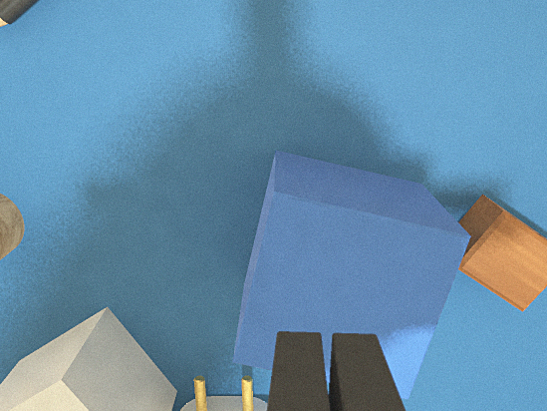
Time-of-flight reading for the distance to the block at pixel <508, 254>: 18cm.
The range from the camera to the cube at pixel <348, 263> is 15cm.
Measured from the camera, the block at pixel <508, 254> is 18cm away.
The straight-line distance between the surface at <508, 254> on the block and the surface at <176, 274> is 12cm.
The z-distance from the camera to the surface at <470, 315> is 21cm.
